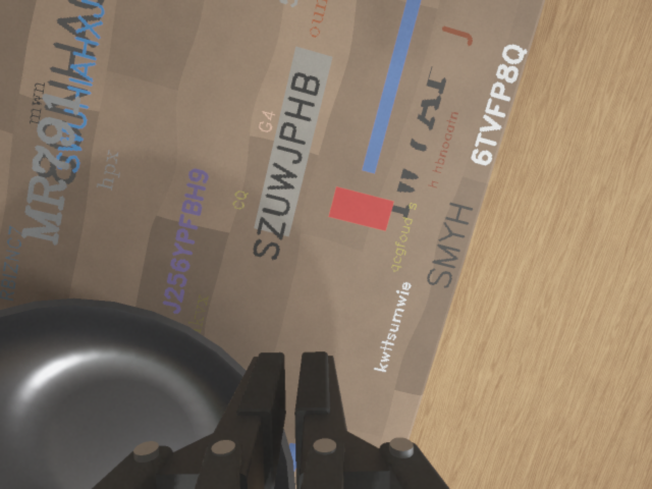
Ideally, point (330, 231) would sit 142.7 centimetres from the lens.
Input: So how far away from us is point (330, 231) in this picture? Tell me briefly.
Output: Close to 21.3 centimetres.
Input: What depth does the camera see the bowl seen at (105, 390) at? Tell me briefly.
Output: Depth: 21.5 centimetres.
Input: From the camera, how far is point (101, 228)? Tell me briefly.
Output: It's about 20.6 centimetres away.
